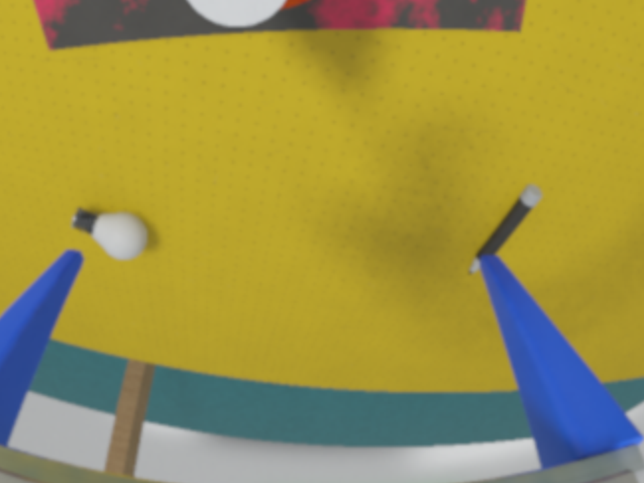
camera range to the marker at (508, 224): 17.9 in
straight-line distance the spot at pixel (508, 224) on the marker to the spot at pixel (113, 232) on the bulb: 15.8 in
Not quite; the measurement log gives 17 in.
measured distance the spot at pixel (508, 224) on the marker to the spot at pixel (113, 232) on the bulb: 17 in
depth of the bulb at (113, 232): 18.5 in
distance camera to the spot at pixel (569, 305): 26.6 in
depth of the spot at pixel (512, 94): 14.9 in
